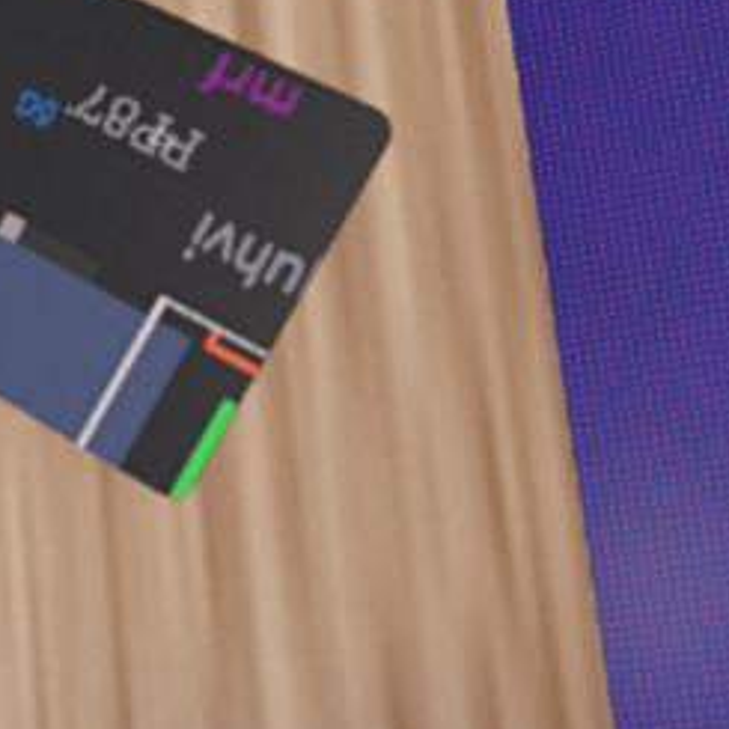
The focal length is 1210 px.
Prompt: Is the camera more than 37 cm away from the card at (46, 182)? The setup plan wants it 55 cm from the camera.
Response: no

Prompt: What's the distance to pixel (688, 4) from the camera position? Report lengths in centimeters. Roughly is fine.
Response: 106 cm

